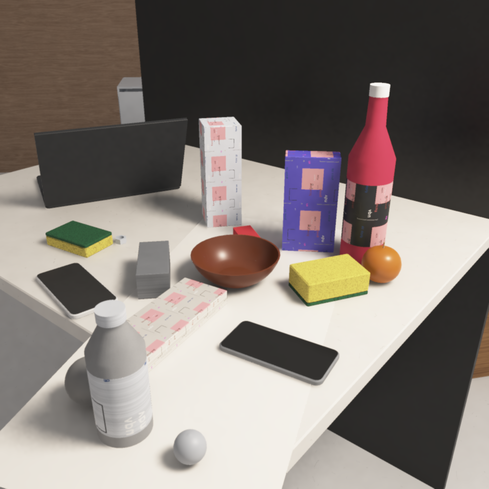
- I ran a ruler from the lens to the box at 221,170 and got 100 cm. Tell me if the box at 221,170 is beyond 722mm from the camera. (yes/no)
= yes
